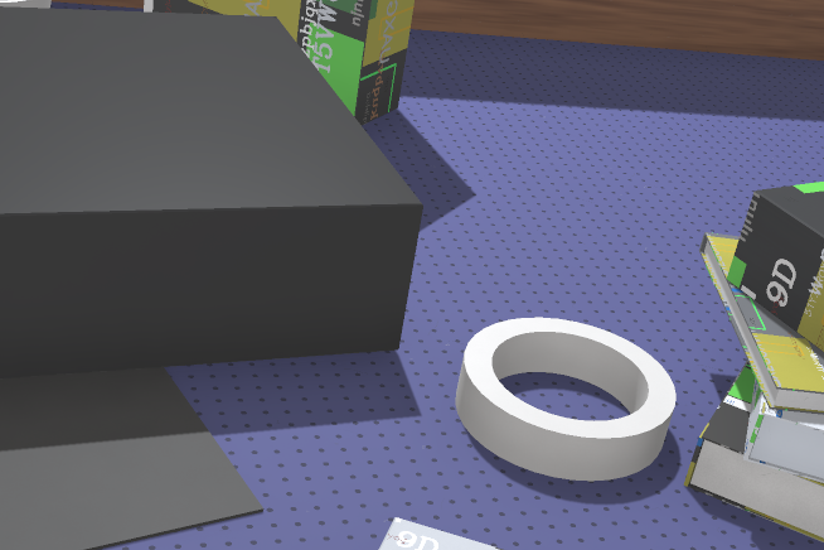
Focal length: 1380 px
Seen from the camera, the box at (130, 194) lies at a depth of 597 millimeters.
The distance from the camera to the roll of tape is 613 millimeters.
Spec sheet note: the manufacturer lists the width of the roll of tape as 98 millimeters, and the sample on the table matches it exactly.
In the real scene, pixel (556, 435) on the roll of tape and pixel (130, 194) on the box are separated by 213 millimeters, point to point.
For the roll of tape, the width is 98 millimeters.
